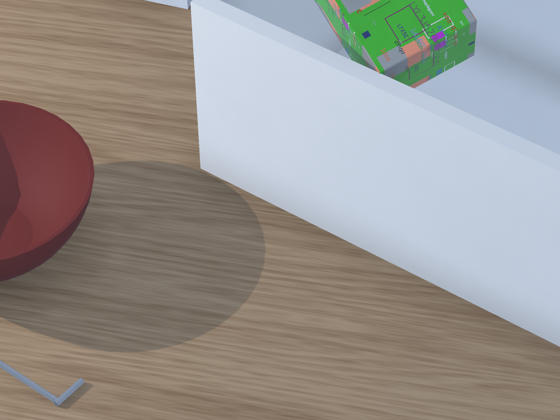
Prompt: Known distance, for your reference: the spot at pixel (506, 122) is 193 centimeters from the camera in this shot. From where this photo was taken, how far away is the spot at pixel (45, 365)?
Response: 175 centimeters

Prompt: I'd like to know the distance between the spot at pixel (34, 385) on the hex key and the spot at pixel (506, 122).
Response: 49 centimeters

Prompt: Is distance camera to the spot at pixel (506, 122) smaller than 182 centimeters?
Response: no

